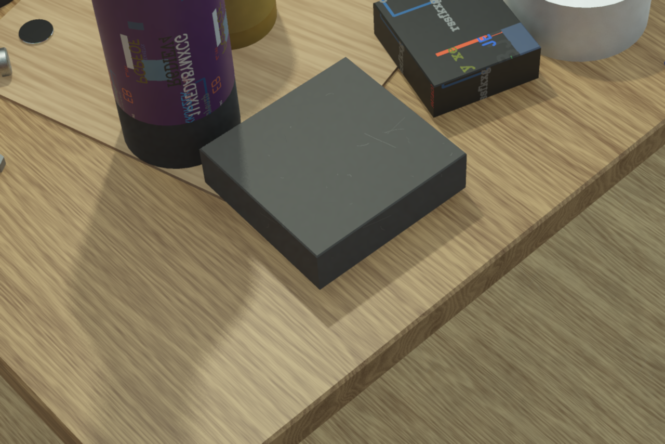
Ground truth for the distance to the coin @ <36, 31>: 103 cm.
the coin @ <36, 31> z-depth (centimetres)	103
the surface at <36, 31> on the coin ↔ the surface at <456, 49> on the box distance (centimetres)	30
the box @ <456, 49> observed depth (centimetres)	96
